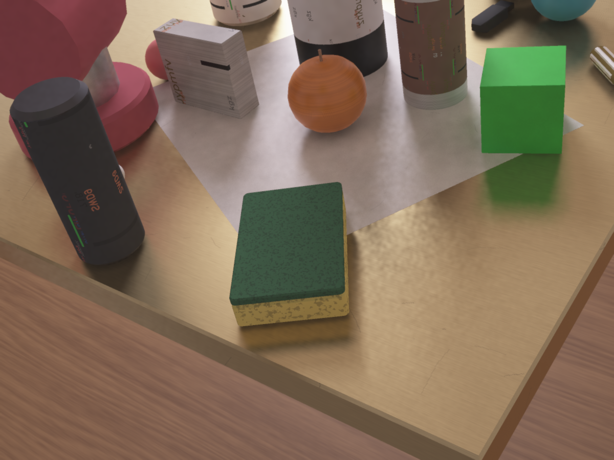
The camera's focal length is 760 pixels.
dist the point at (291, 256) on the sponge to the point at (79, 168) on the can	15.5 cm
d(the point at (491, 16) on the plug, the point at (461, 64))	13.9 cm
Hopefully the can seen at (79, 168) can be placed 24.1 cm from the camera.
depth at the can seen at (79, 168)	51.2 cm
